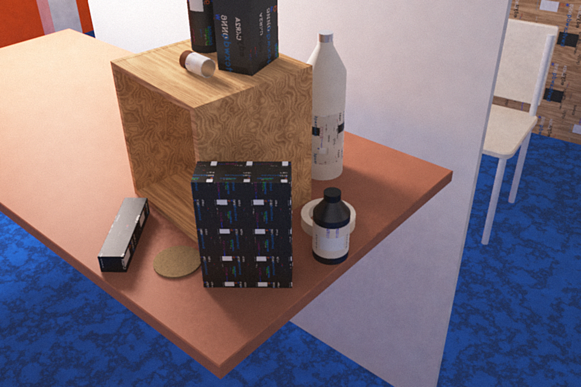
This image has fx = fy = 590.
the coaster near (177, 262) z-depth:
105cm
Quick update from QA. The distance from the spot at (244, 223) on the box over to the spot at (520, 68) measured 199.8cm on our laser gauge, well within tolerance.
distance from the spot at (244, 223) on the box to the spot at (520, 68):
199.8cm
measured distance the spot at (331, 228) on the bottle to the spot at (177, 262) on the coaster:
28.2cm
